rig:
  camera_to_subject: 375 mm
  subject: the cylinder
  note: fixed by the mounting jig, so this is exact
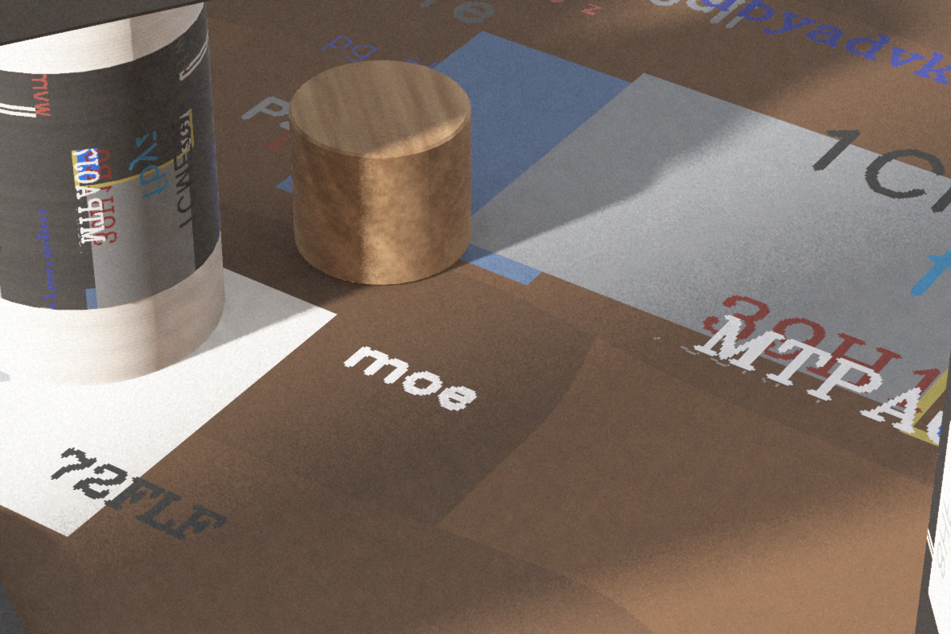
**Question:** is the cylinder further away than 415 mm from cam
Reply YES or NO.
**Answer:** NO

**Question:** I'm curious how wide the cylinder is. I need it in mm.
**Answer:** Approximately 25 mm

